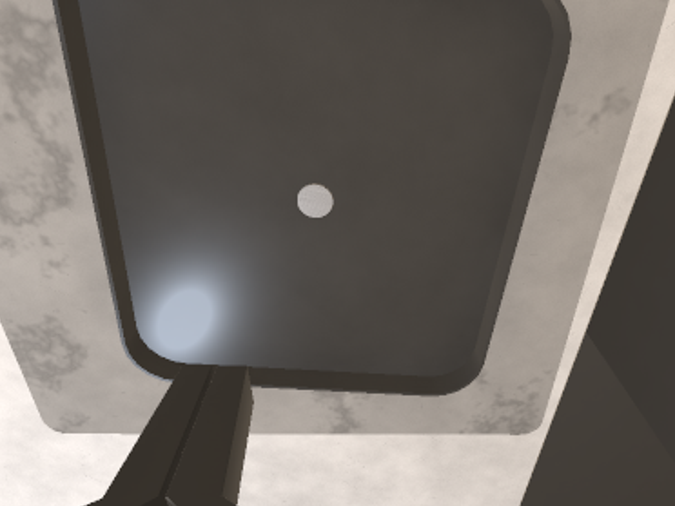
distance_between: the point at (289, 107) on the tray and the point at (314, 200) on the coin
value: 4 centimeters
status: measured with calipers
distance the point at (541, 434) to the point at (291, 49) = 25.8 centimeters
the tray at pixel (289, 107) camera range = 19 centimeters
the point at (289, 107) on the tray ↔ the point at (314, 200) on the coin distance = 4 centimeters
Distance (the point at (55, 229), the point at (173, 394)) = 20.1 centimeters
